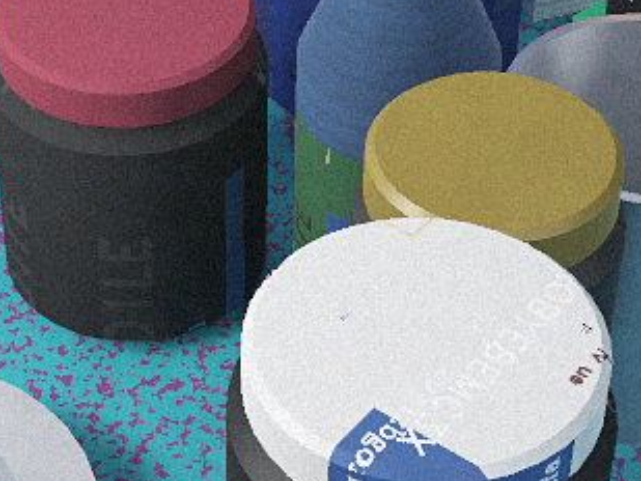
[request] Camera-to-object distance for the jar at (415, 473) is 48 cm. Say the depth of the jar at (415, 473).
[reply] The depth is 48 cm.
